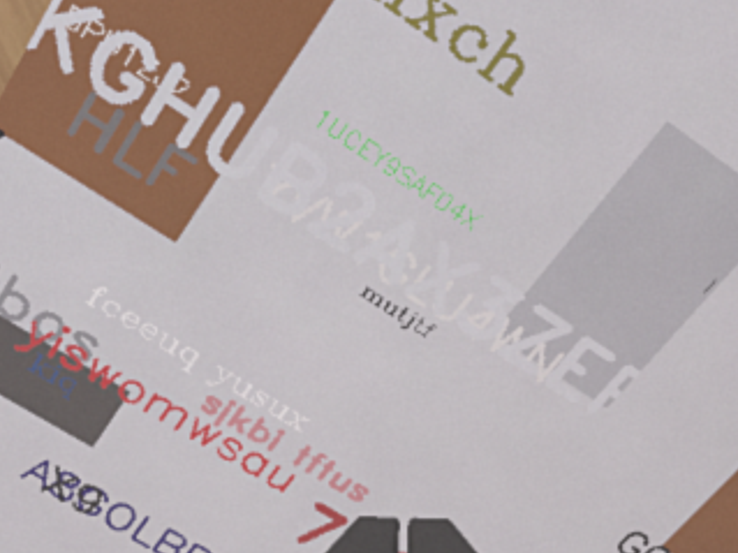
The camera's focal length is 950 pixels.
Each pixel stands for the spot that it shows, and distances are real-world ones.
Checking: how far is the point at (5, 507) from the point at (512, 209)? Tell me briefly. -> About 13 cm apart.
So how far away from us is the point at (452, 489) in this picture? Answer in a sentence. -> I'd say 20.6 cm.
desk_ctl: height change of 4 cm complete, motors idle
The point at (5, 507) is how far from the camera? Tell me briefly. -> About 21.4 cm.
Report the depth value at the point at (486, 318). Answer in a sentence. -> It's 19 cm away.
